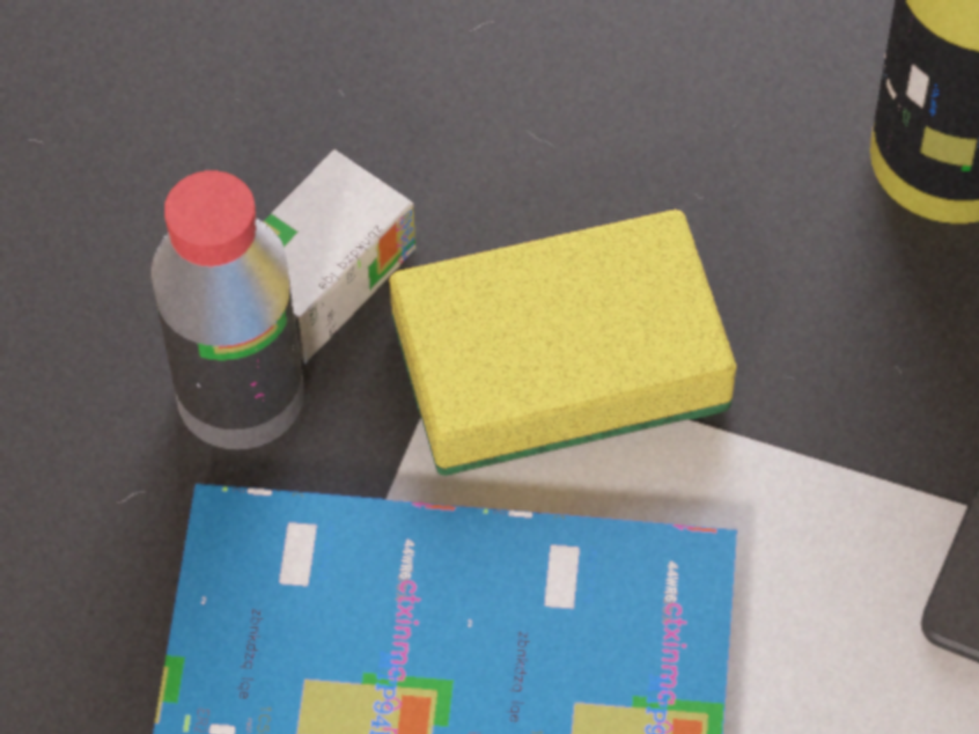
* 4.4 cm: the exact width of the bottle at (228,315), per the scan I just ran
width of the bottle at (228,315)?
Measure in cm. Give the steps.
Real size = 4.4 cm (from the question)
No estimate is needed, so the answer is 4.4 cm.
